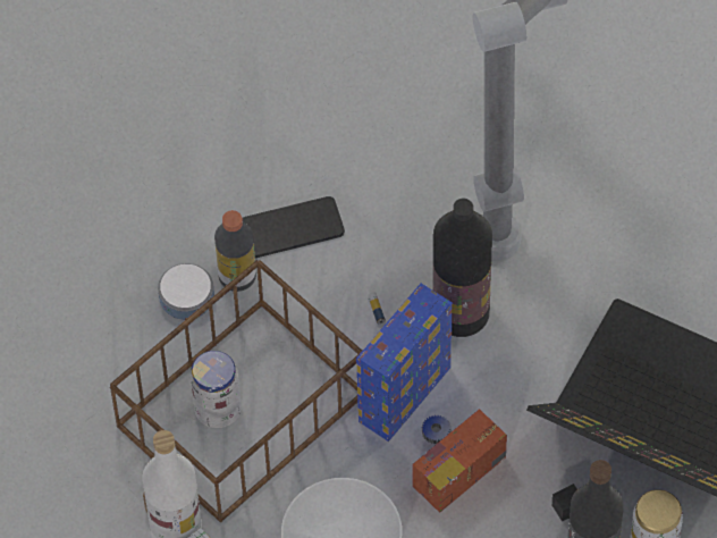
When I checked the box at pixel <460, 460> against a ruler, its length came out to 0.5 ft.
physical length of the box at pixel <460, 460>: 0.5 ft
